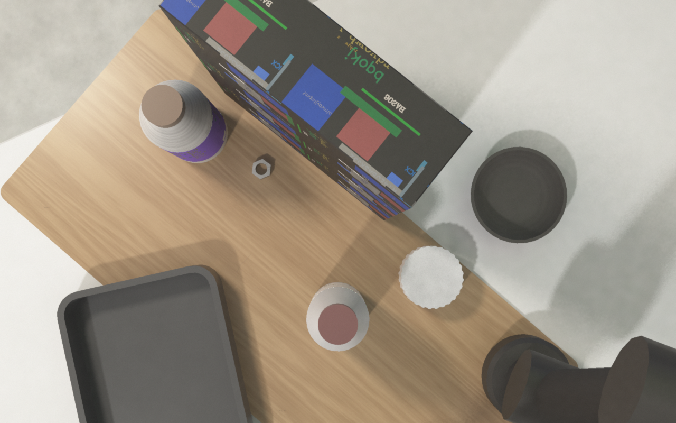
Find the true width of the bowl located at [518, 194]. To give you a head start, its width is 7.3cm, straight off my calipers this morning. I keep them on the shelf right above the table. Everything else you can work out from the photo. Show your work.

Physical span ≈ 7.3 cm (as stated)
Answer: 7.3 cm
